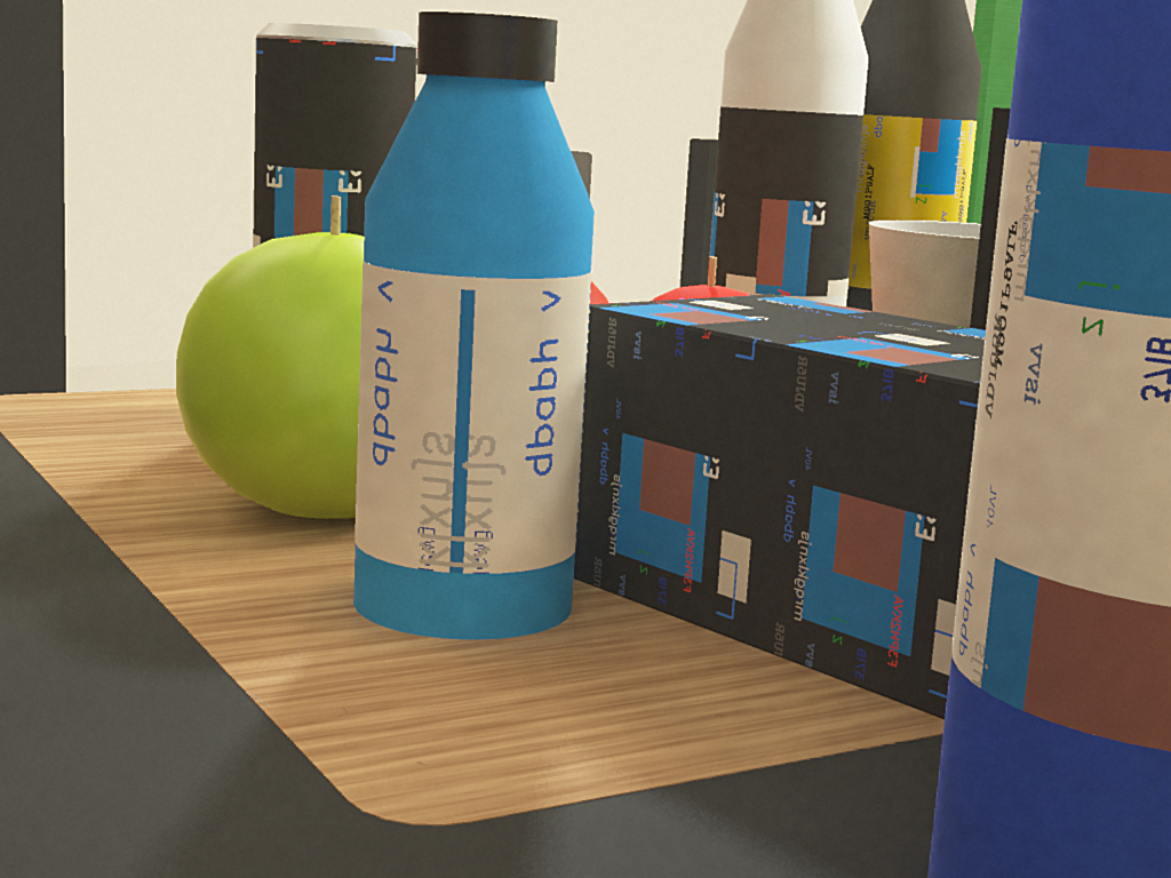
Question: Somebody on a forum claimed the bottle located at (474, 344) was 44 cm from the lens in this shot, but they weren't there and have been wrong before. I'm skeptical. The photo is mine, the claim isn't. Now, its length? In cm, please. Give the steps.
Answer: Distance ≈ 34.9 cm
Edges: (459, 638), (489, 14)
Size in pixels = √((489 − 459)² + (638 − 14)²) = 625 px
Focal length ≈ 1650 px
True size = distance × size in pixels / focal length = 34.9 × 625 / 1650 = 13.2 cm
